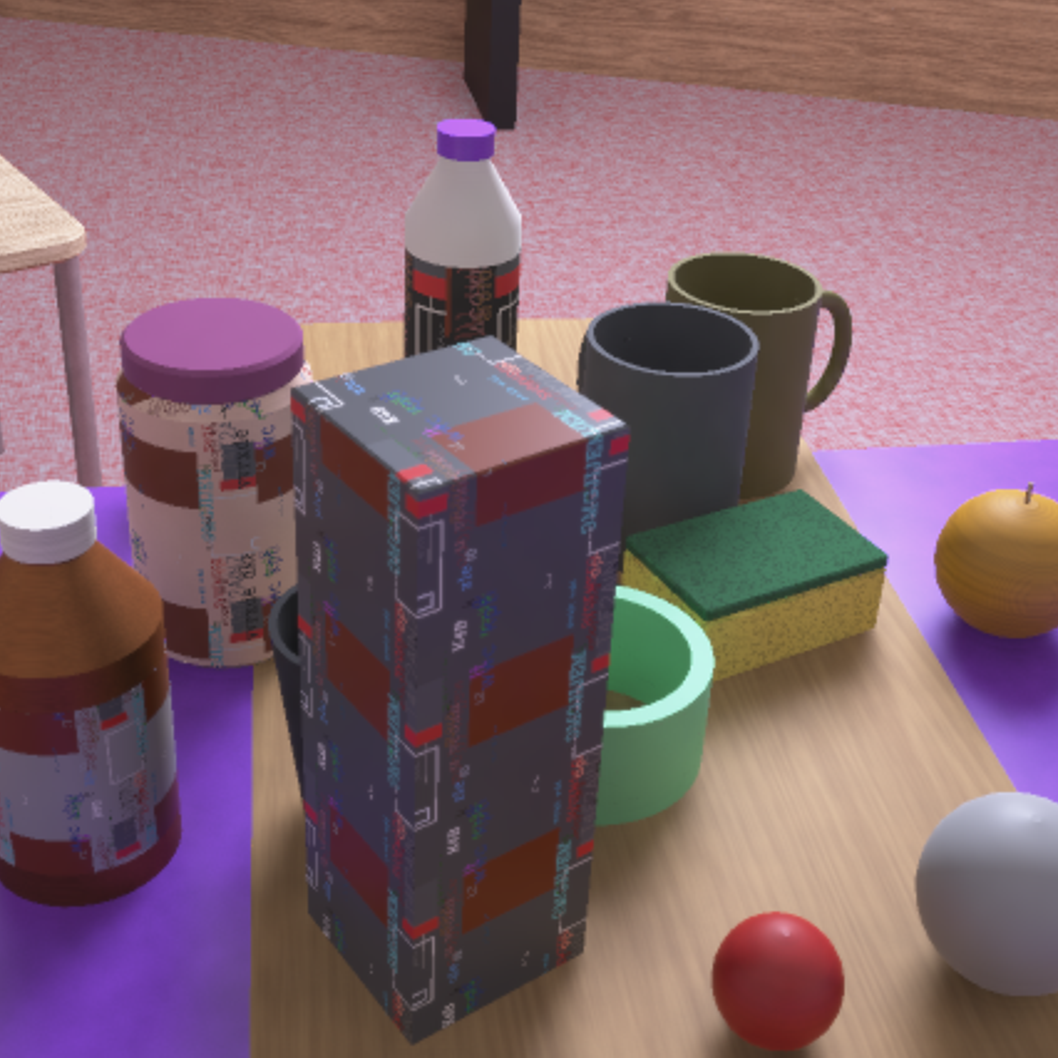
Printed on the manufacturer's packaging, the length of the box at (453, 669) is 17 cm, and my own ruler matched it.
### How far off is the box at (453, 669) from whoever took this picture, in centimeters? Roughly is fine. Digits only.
34

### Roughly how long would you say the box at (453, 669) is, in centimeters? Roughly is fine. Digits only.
17

